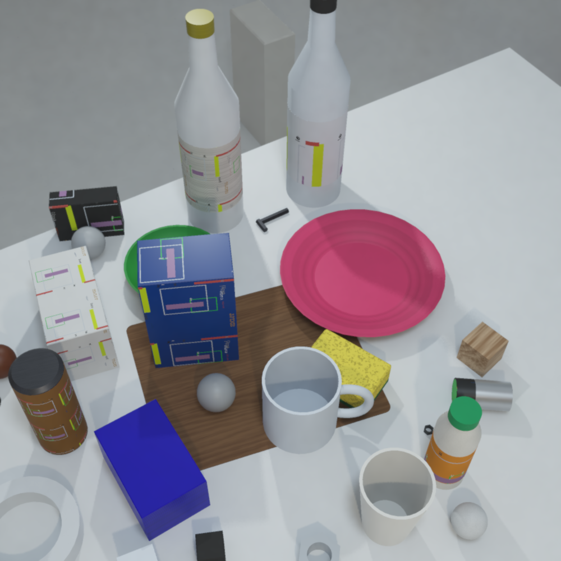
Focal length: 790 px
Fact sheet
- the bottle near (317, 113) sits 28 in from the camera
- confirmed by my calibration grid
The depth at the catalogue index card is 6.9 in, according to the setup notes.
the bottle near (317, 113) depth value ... 28 in
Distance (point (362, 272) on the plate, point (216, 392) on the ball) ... 8 in
